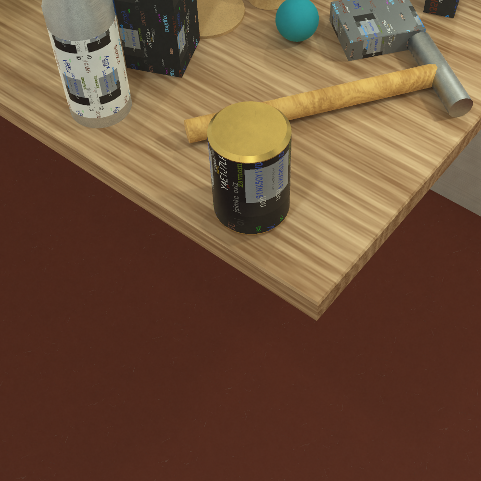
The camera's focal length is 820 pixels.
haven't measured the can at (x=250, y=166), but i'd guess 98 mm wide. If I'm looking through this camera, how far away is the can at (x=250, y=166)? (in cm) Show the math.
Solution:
Physical span ≈ 7.1 cm
Edge pixels: (210, 168), (290, 168)
Span in the image = 290 − 210 = 80 px
Depth = focal length × physical span ÷ span in the image = 820 × 7.1 ÷ 80 = 72.8 cm
